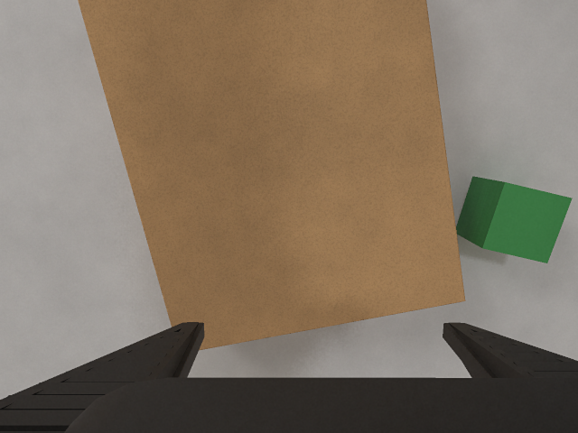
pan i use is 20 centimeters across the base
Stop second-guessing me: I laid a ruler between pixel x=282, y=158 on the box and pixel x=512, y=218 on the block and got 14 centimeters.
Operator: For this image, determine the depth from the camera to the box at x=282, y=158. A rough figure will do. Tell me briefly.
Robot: 21 centimeters.
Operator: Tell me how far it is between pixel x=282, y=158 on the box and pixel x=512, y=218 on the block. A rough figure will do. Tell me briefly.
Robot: It's 14 centimeters.
